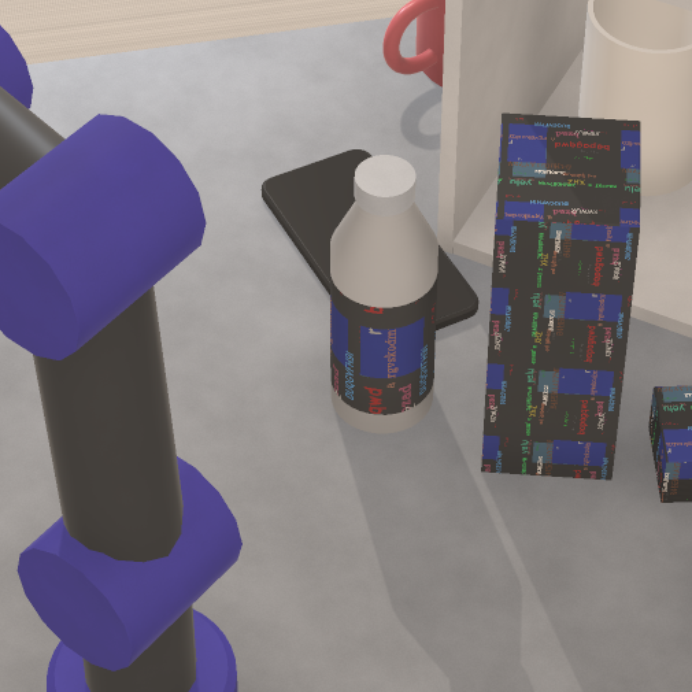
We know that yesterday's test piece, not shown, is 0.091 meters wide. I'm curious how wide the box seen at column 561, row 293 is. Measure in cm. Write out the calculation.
Depth ≈ 120.9 cm
Opposite edges: (490, 292), (630, 300)
Span in pixels = sqrt((630 - 490)^2 + (300 - 292)^2) = 140 px
Focal length ≈ 2520 px
True span = depth * span in pixels / focal length = 120.9 * 140 / 2520 = 6.7 cm
